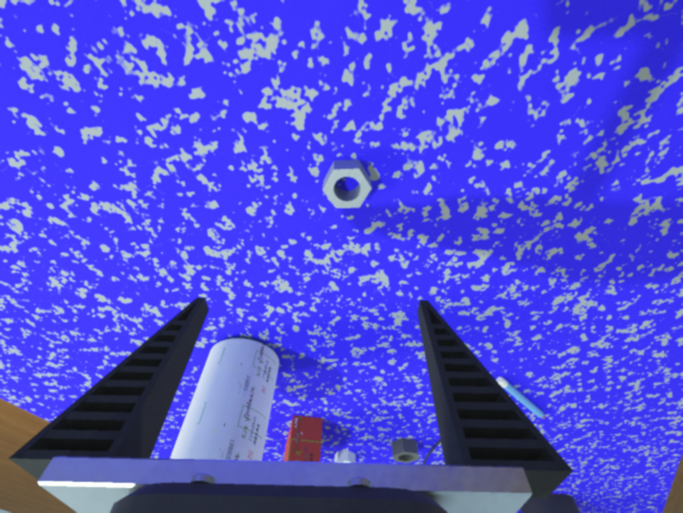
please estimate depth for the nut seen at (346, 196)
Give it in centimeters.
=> 21.3
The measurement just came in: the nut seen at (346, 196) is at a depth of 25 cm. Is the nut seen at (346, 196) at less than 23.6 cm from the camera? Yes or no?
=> No.
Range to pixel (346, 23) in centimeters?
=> 19.1
